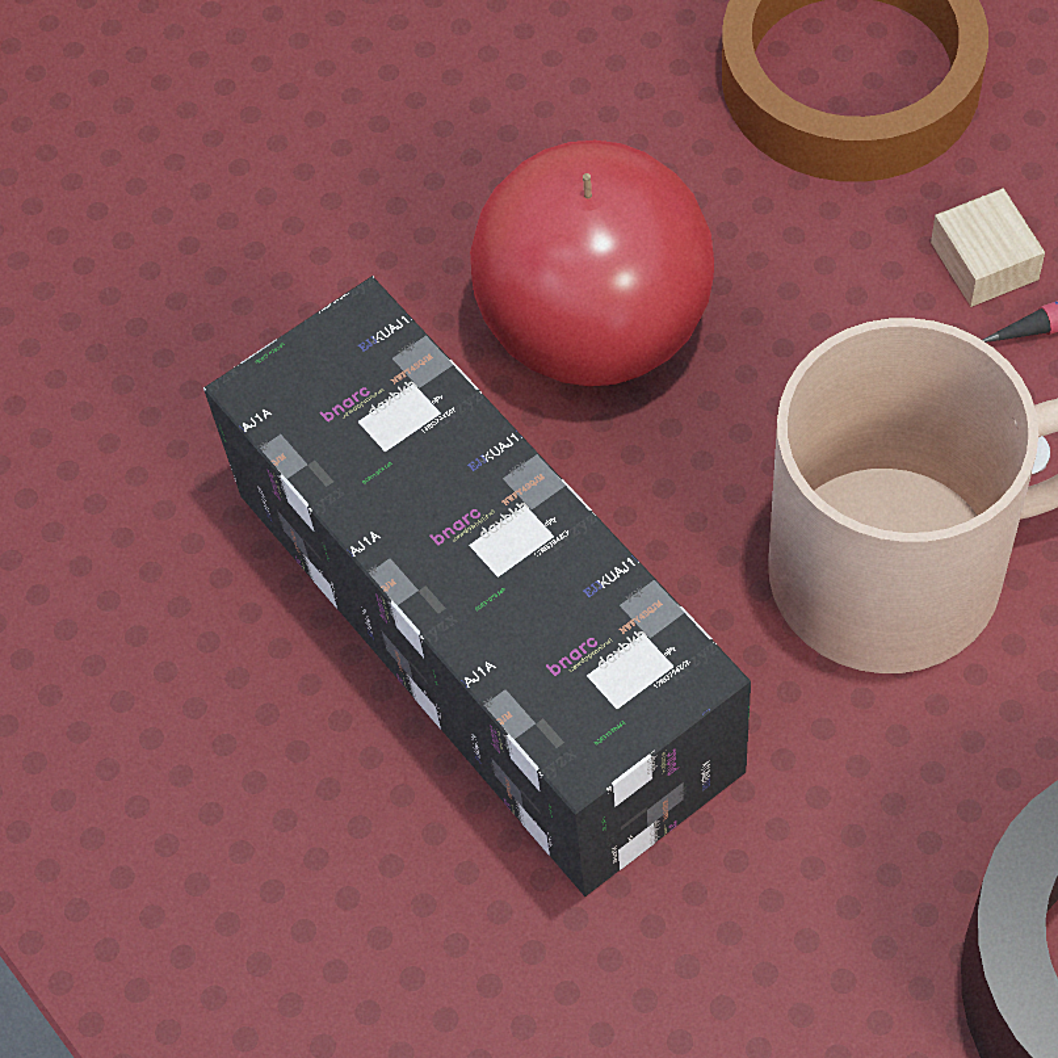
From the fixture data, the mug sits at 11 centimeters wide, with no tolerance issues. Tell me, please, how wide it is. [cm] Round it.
11 centimeters.
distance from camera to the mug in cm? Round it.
98 centimeters.
